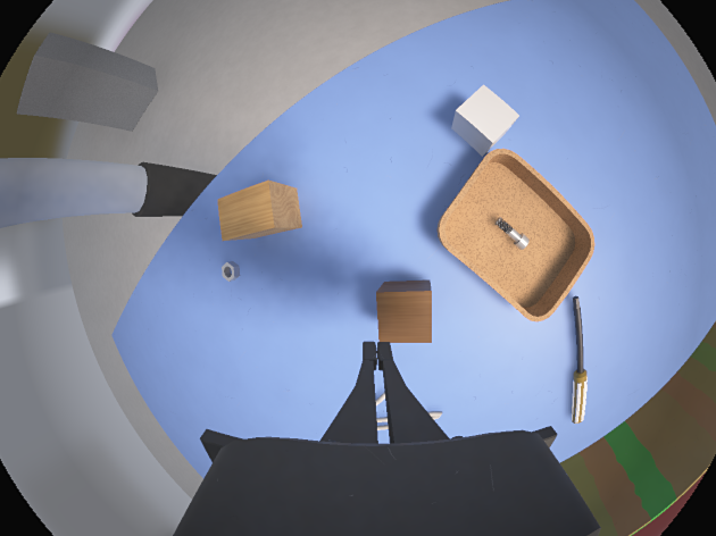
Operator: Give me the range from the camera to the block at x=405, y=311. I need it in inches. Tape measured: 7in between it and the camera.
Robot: 7in, as you mentioned.
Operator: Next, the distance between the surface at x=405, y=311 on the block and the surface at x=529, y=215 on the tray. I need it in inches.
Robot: 5.3in
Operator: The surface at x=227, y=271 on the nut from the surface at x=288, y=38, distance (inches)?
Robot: I get 47.9in.
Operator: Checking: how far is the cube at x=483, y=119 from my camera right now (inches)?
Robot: Depth: 5.7in.
